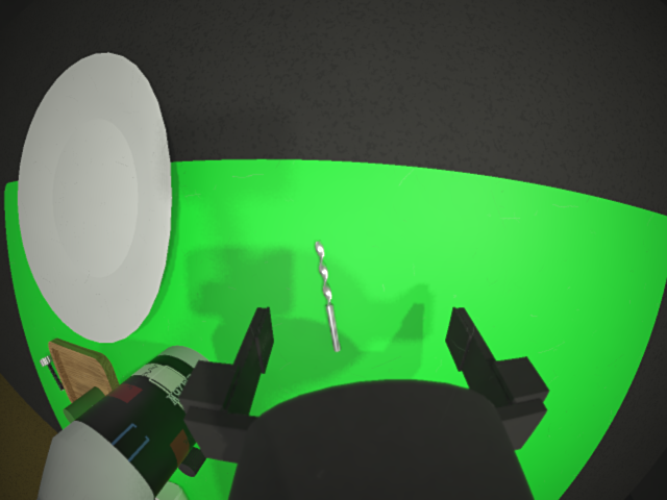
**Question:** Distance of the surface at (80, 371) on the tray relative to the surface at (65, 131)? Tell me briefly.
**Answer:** About 0.232 m.

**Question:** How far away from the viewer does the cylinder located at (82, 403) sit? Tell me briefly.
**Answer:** About 0.188 m.

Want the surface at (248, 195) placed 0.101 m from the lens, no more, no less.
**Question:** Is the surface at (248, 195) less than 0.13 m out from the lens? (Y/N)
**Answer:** N.

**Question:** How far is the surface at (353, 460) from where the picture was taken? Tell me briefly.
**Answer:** 0.038 m.

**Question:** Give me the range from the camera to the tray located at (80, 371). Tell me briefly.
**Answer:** It's 0.216 m away.

